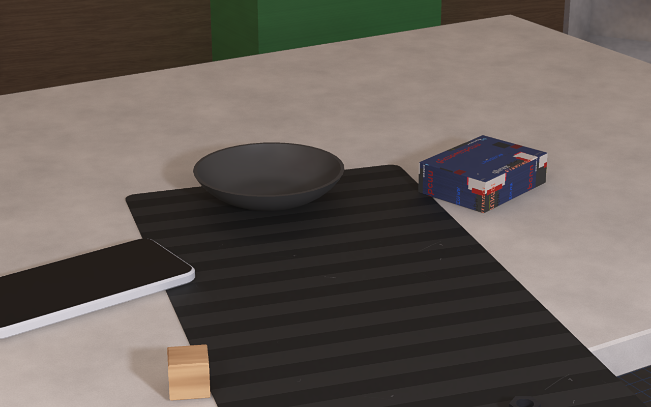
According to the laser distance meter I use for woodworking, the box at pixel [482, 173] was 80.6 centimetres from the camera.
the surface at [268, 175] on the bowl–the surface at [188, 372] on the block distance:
27.6 centimetres
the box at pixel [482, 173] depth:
80.6 centimetres
